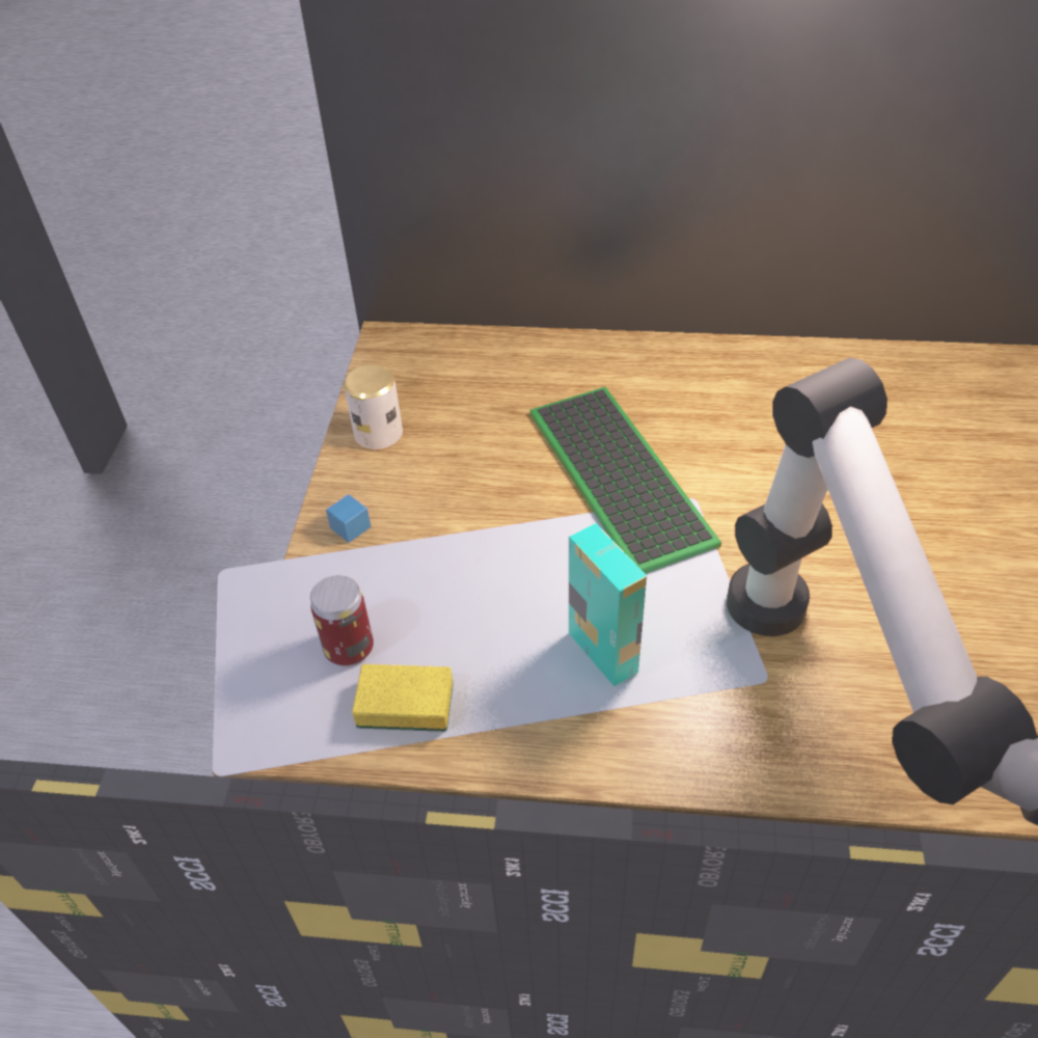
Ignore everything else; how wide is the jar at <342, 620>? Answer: 0.06 m
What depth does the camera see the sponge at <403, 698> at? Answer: 1.23 m
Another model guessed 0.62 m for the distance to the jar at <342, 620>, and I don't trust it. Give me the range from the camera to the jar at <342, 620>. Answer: 1.23 m
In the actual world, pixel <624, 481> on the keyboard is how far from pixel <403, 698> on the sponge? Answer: 0.47 m
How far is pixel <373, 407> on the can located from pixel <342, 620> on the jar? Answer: 0.39 m
